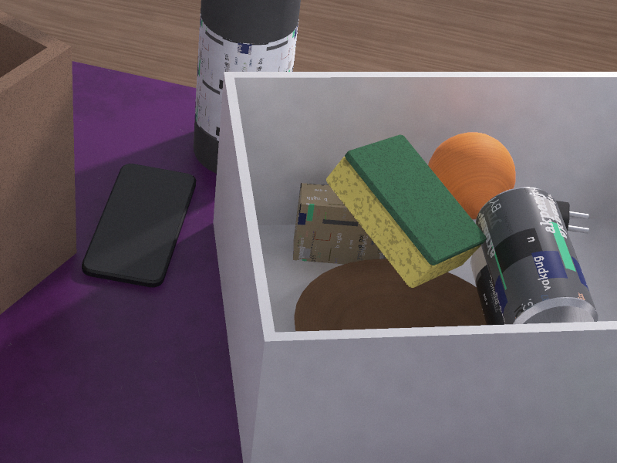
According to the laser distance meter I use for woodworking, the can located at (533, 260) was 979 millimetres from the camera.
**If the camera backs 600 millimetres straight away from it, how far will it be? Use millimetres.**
1579 millimetres

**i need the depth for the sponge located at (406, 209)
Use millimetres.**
995 millimetres

